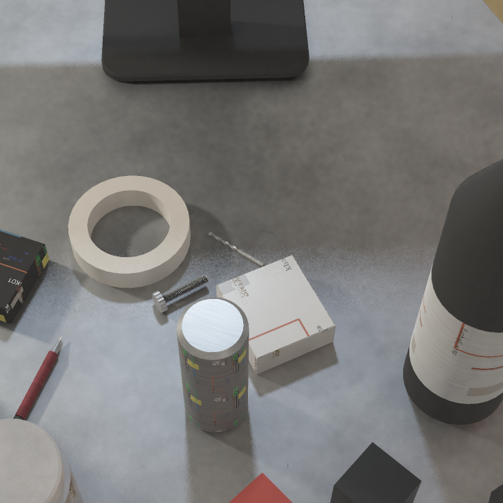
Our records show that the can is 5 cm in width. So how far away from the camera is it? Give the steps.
Physical size = 5.0 cm (your figure)
Opposite edges: (180, 364), (248, 364)
Size in pixels = 248 - 180 = 68 px
Focal length ≈ 1000 px
Depth = focal length · physical size / size in pixels = 1000 · 5.0 / 68 = 73.5 cm
